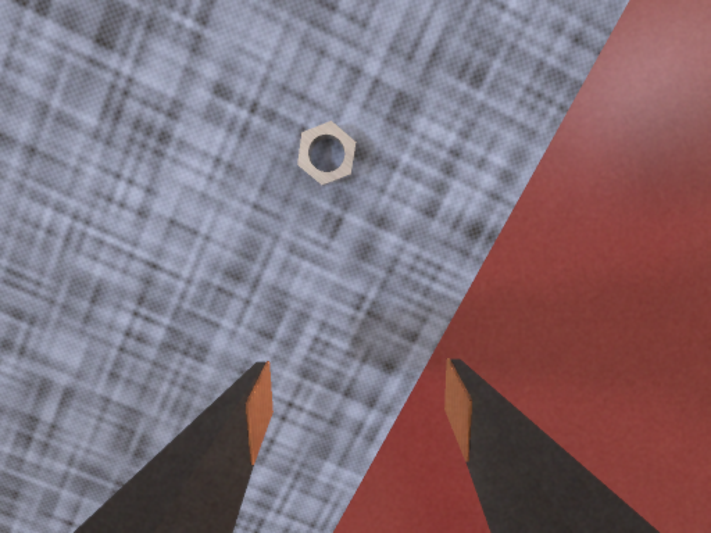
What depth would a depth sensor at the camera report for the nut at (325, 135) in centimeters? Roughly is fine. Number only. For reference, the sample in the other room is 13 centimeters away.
13
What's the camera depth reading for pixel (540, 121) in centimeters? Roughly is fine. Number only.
14
